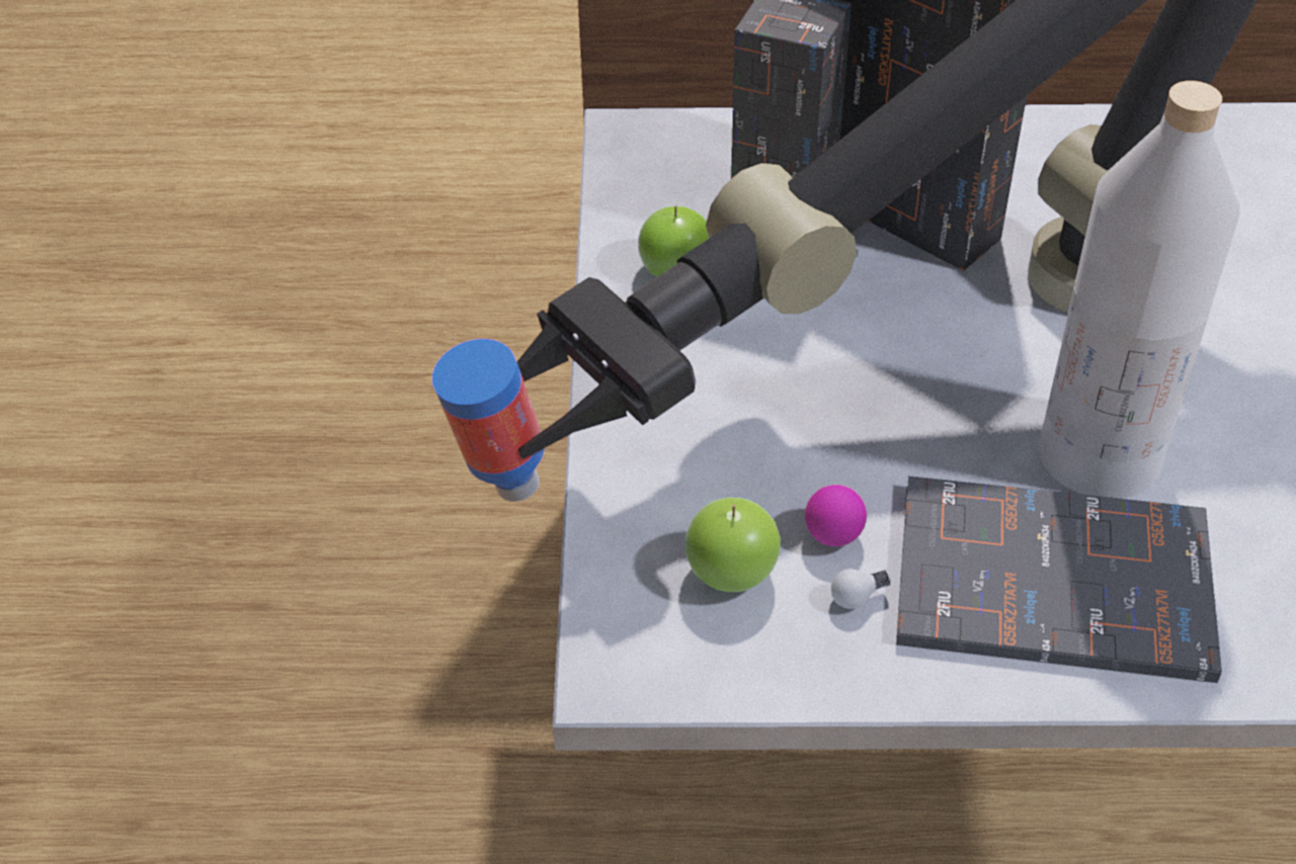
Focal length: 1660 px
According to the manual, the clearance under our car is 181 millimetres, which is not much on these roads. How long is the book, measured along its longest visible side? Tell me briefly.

The span of the book along its longest direction is 207 millimetres.

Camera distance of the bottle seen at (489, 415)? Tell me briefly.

The camera is separated from the bottle seen at (489, 415) by 1037 millimetres.

